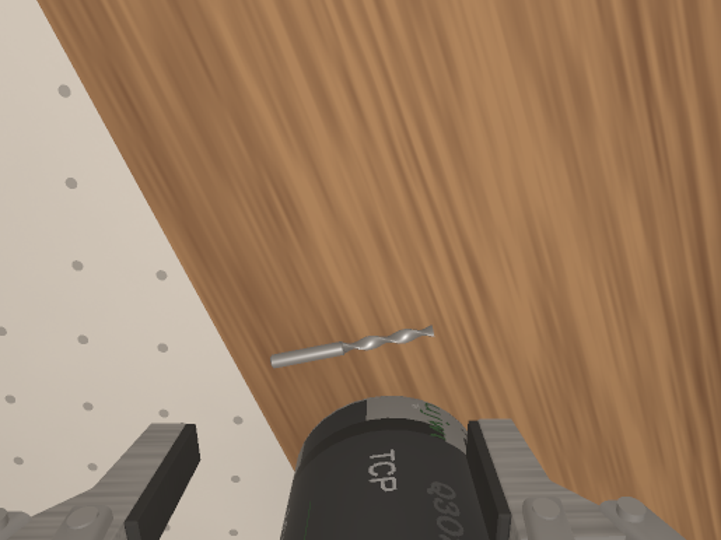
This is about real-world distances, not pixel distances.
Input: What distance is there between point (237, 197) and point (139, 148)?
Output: 3 cm.
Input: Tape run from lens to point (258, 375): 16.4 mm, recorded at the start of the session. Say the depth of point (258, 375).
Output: It looks closer to 16.4 cm, so I'd double-check that 16.4 mm.
